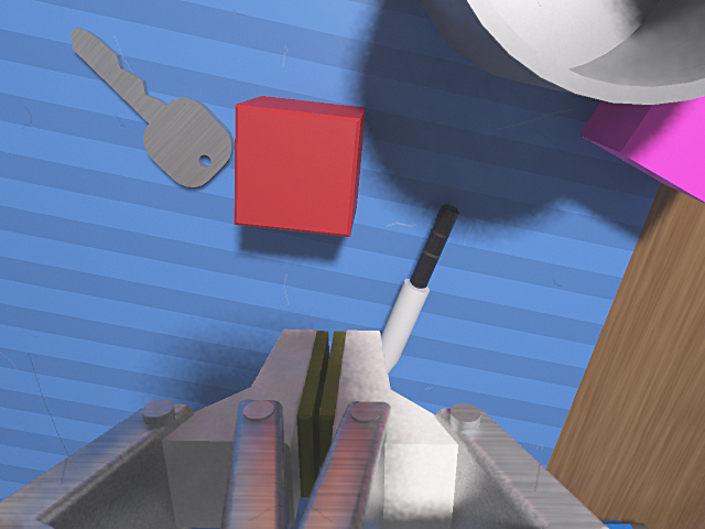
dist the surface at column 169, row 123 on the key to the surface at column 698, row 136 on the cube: 15.2 cm.
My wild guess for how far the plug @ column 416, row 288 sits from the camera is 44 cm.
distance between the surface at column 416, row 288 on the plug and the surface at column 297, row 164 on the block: 6.3 cm.
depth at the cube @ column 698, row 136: 13.5 cm.
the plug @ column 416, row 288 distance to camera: 18.4 cm.
